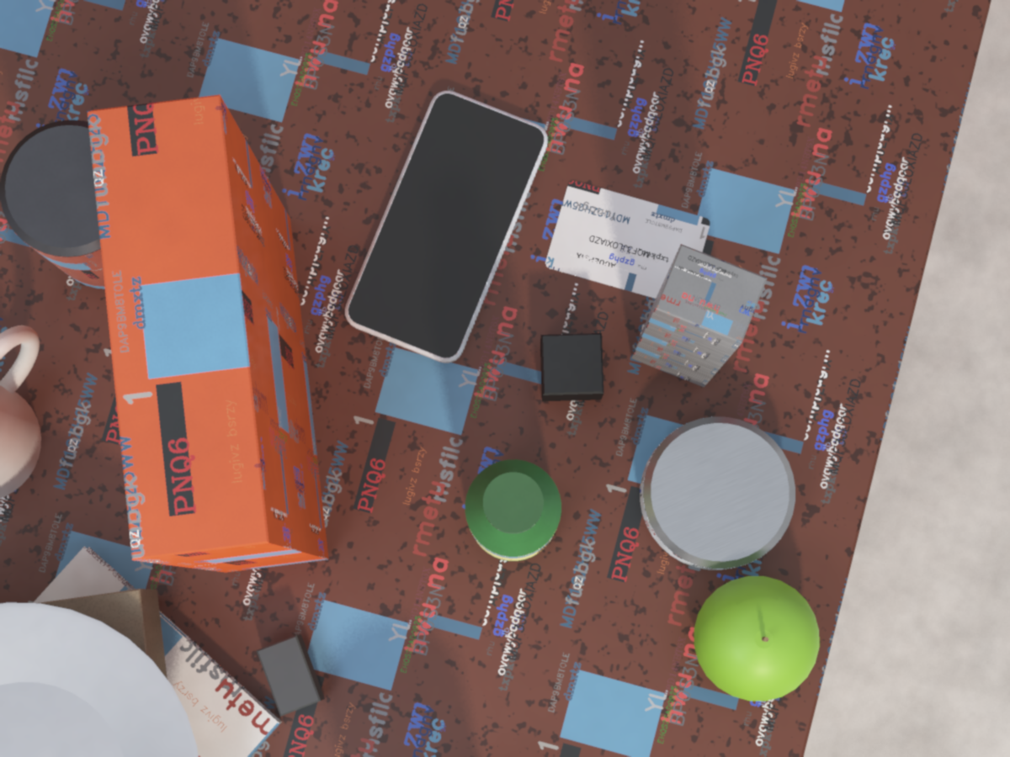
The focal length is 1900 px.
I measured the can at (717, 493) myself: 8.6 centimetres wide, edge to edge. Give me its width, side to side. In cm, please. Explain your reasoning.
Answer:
Physical size = 8.6 cm (your figure)
Answer: 8.6 cm
